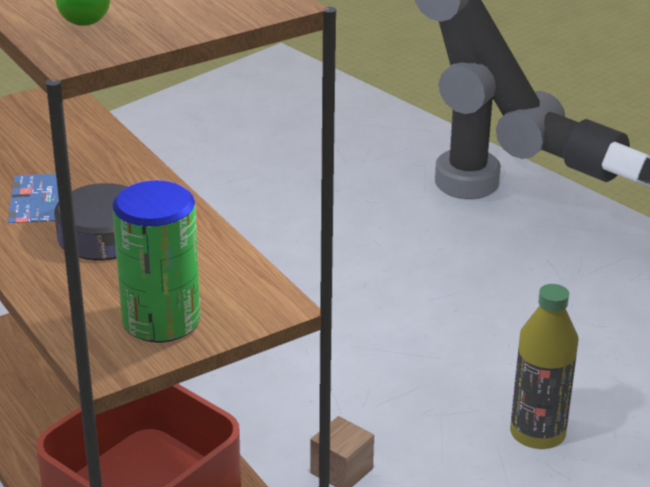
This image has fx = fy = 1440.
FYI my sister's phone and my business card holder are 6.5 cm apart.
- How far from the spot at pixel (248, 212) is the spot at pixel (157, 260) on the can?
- approximately 77.4 cm
